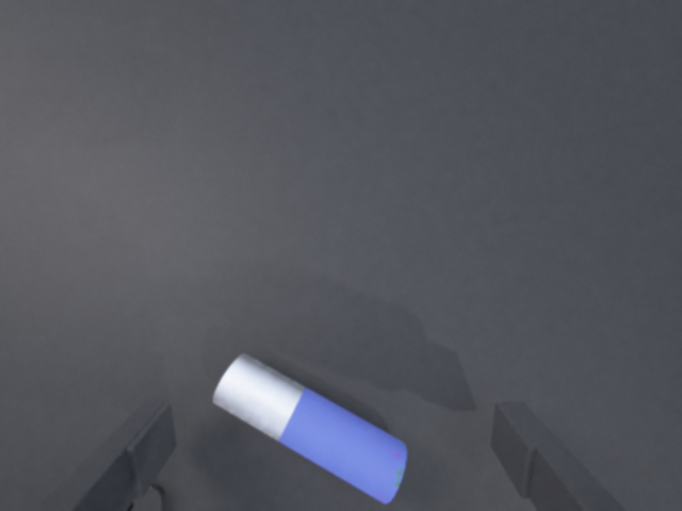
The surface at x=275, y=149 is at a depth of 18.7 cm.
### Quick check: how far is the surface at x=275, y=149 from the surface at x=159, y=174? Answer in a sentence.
I get 7.1 cm.

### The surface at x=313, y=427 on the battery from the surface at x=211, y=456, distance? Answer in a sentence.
It comes to 5.7 cm.

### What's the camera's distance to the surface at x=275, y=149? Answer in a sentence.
The depth is 18.7 cm.

